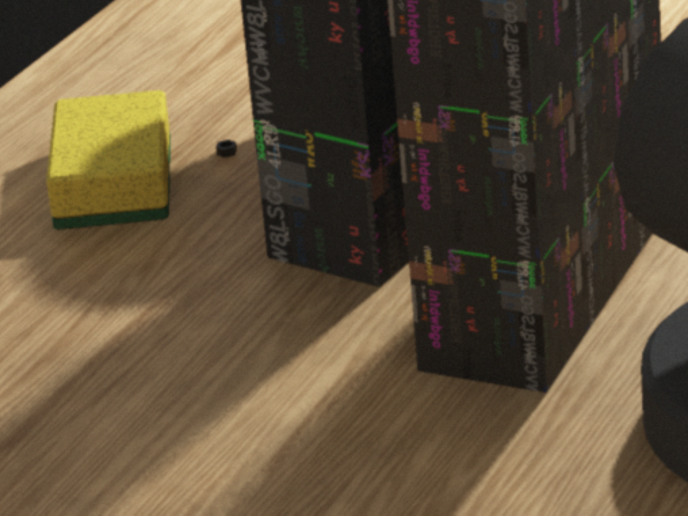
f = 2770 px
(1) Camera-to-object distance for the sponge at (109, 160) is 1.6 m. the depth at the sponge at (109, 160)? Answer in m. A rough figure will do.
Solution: 1.6 m
